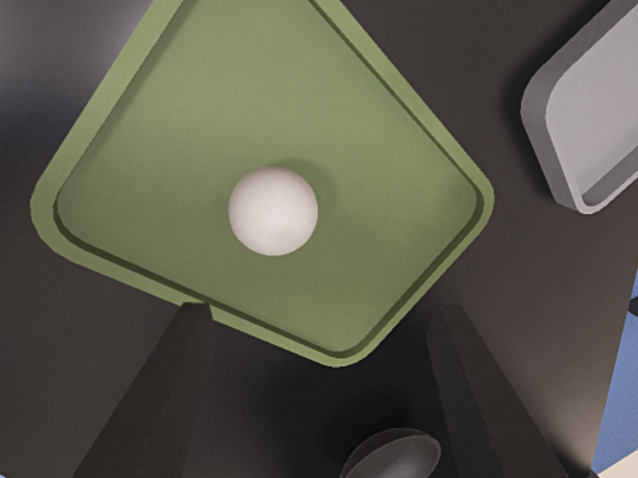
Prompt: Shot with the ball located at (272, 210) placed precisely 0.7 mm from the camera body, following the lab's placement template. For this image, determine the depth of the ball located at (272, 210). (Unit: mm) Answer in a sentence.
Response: About 154 mm, going by the photo. Is 0.7 mm a typo?

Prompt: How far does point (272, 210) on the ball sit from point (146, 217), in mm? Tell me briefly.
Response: Around 69 mm.

